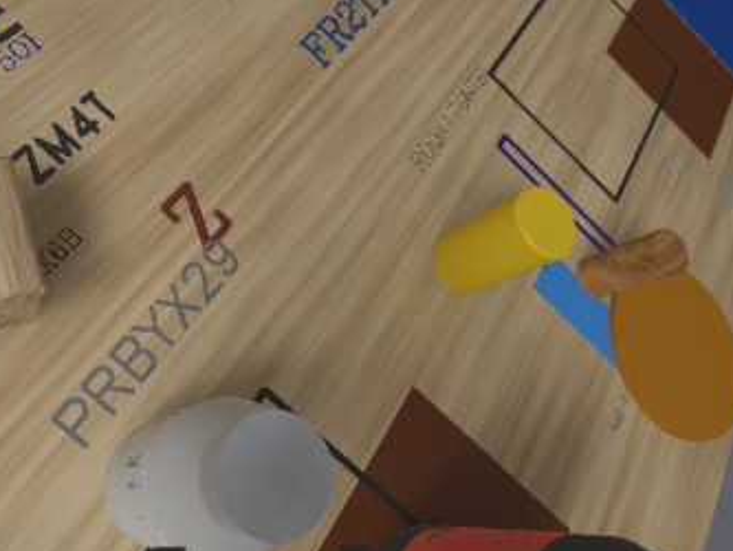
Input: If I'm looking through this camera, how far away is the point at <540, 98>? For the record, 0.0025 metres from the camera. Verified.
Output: 0.0025 metres can't be right. It looks like about 0.409 metres.
